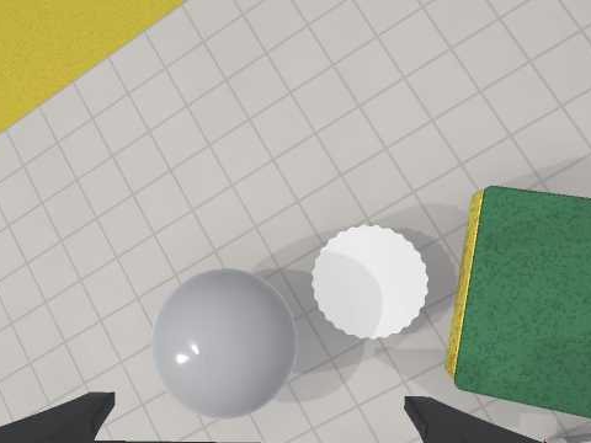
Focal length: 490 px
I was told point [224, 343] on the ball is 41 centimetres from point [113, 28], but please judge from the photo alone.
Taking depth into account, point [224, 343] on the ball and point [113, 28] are 121.4 centimetres apart.
